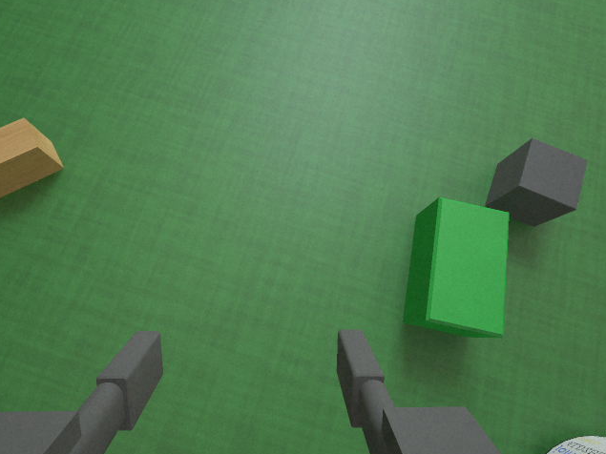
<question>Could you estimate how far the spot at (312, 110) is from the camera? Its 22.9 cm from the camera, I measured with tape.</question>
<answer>22.9 cm</answer>
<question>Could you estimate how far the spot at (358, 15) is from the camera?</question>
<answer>25.4 cm</answer>
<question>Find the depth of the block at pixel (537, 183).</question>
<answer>19.2 cm</answer>
